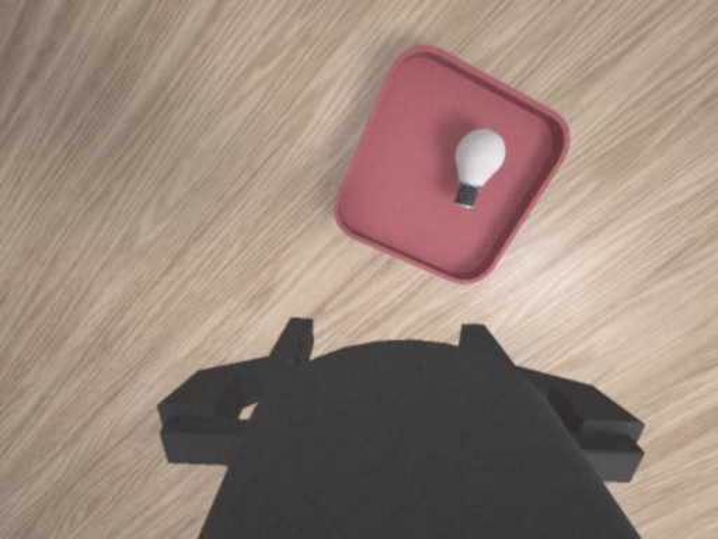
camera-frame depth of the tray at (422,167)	17.7 cm
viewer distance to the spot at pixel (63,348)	22.8 cm
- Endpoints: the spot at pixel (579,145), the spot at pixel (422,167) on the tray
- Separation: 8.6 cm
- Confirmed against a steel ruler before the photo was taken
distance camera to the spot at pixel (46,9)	15.5 cm
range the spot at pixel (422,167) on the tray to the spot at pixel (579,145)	8.6 cm
